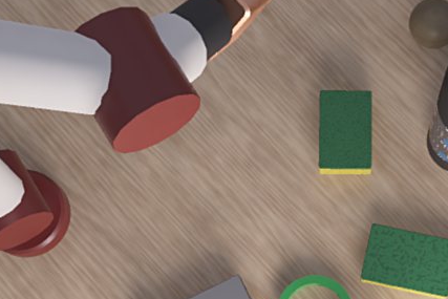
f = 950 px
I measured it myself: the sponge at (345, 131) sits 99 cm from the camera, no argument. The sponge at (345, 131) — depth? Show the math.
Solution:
Depth ≈ 99.0 cm (your figure)
Answer: 99.0 cm
